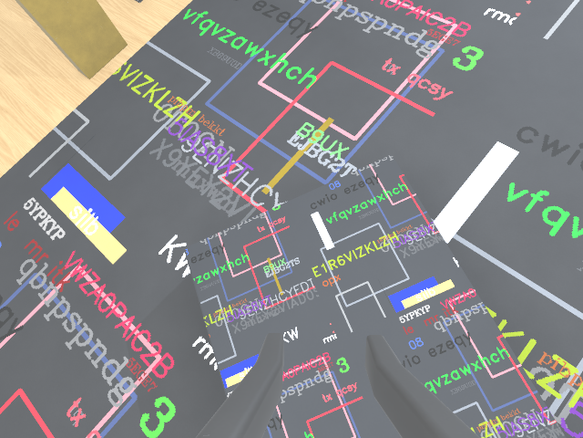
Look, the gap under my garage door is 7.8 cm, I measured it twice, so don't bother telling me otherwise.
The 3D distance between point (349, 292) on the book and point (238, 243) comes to 7.2 cm.
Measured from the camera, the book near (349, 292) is 23.3 cm away.
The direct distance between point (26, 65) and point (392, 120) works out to 181.5 cm.
